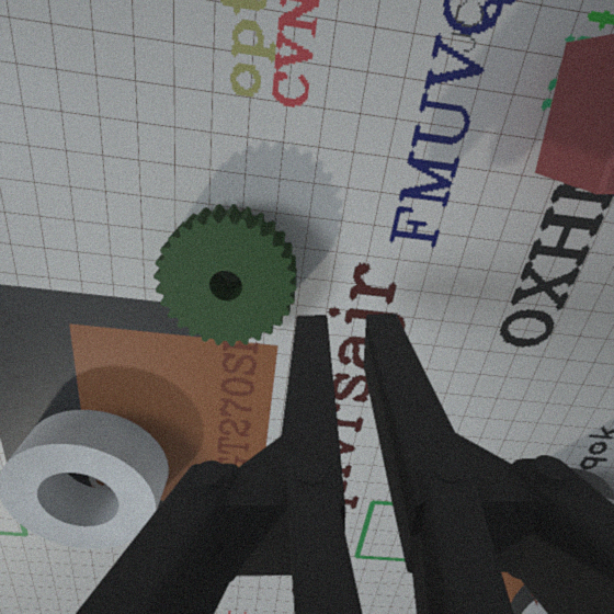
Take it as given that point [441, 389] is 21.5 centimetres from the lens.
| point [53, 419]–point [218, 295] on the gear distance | 11.9 centimetres. |
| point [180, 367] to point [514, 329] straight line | 16.1 centimetres. |
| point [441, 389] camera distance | 21.5 centimetres. |
